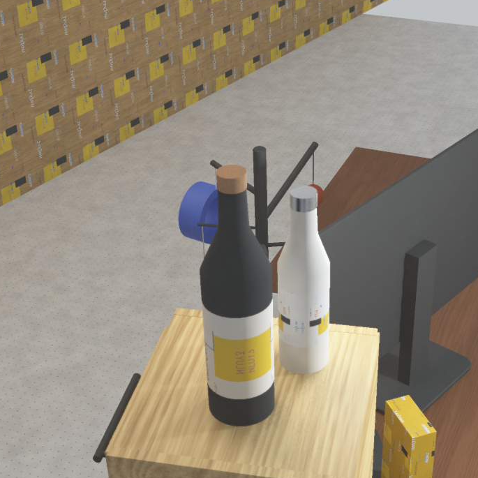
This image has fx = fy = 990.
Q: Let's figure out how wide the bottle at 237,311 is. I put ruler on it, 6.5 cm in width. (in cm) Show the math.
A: Physical size = 6.5 cm (from the question)
No estimate is needed, so the answer is 6.5 cm.
